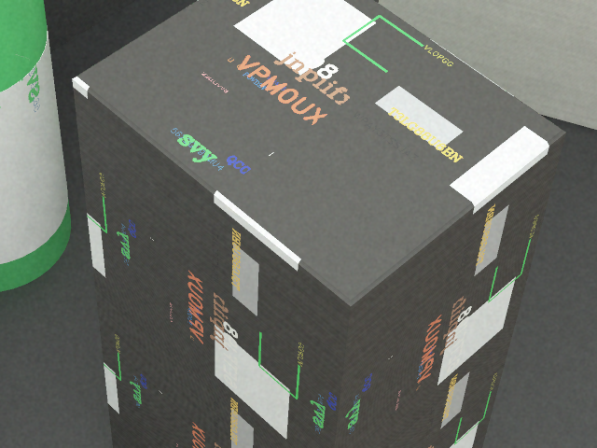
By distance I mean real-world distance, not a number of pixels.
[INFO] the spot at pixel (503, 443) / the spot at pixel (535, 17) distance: 16 centimeters
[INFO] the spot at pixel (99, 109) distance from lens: 33 centimeters
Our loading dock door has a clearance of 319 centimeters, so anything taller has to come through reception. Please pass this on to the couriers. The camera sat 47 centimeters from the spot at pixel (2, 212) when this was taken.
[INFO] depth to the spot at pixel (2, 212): 47 centimeters
